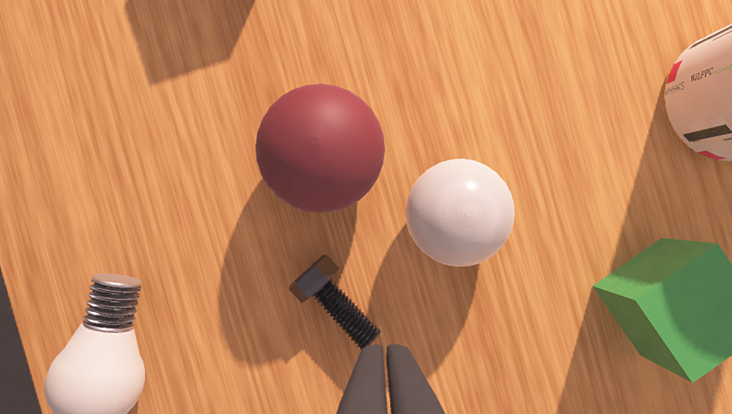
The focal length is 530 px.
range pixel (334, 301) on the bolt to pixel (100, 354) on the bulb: 0.121 m
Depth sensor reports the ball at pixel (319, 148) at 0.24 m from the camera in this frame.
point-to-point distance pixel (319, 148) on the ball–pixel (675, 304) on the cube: 0.186 m
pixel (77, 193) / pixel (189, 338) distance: 0.105 m
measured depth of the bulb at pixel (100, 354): 0.266 m
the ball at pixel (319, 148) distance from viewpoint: 0.24 m
